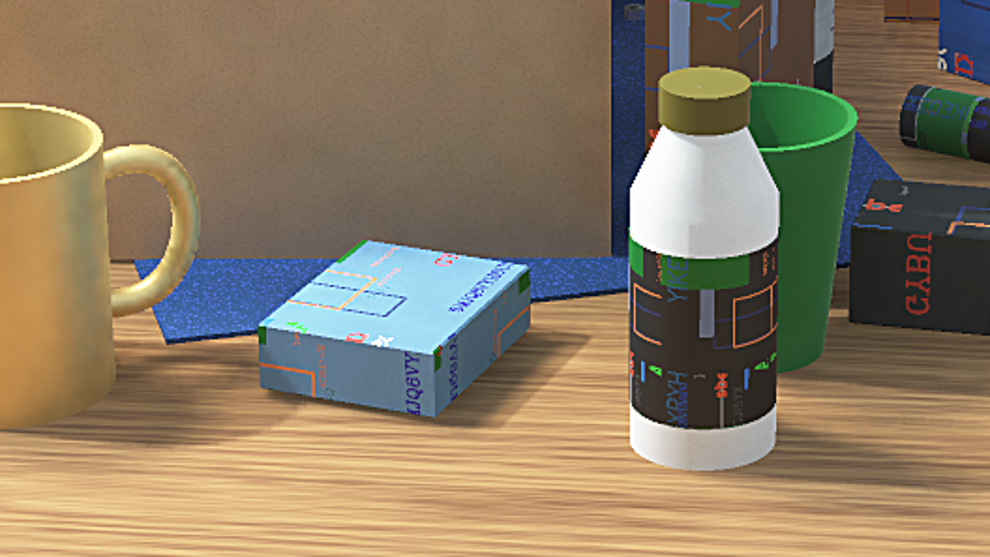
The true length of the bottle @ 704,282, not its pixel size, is 0.13 m.
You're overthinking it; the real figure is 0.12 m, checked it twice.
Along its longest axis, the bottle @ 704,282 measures 0.12 m.
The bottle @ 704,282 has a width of 0.04 m.
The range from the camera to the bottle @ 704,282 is 1.11 m.
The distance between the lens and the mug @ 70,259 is 1.14 m.
